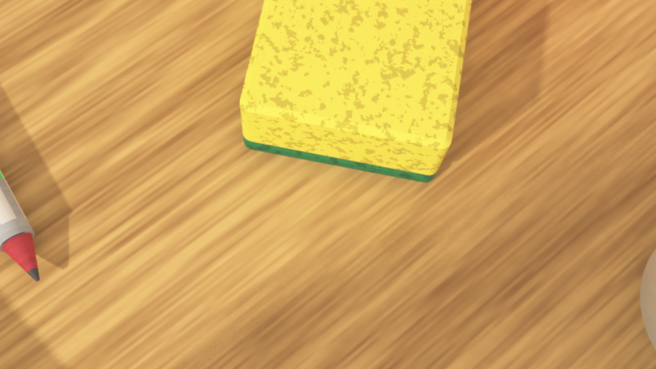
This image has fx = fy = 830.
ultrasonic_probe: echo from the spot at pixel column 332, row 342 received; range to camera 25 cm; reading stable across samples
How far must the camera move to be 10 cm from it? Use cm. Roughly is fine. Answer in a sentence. Going by the figure you gave, it's 15 cm.
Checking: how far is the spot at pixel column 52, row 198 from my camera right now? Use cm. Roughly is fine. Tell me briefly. Depth: 26 cm.
